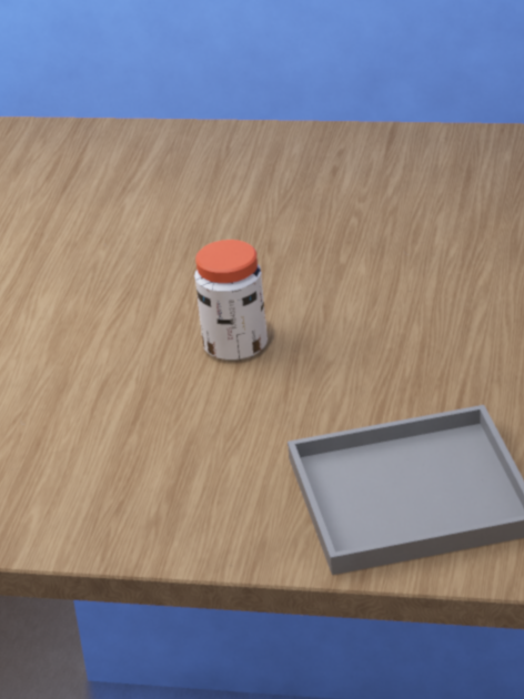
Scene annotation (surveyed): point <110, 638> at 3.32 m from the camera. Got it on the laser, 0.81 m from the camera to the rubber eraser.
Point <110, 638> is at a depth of 3.32 m.
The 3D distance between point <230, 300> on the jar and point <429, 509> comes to 0.35 m.
